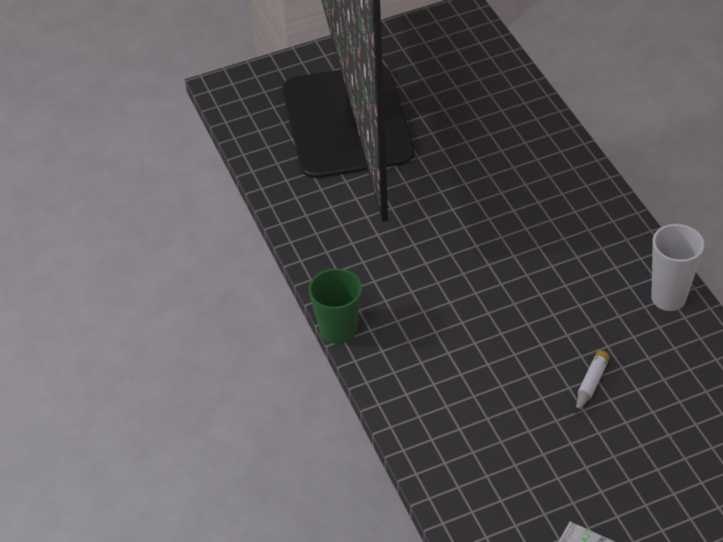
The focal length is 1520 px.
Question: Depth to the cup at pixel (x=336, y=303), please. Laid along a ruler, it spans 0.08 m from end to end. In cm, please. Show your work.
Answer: Actual size = 8.0 cm (from the question)
Opposite edges: (334, 268), (334, 343)
Size in the image = 343 - 268 = 75 px
Depth = focal length * actual size / size in the image = 1520 * 8.0 / 75 = 162.1 cm
